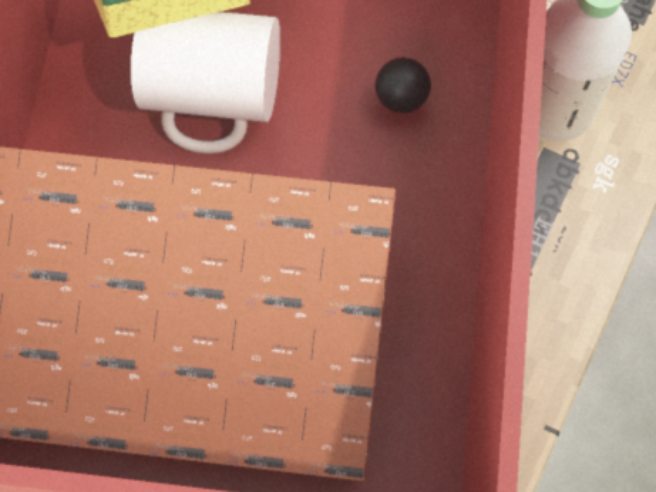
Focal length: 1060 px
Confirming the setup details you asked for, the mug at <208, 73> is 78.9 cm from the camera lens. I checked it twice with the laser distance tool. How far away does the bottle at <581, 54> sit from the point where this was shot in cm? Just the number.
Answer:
74.7
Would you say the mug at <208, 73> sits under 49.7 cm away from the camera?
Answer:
no
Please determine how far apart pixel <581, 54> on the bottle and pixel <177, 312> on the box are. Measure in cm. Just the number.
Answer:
33.8
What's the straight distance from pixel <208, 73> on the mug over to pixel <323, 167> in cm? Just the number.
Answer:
12.9
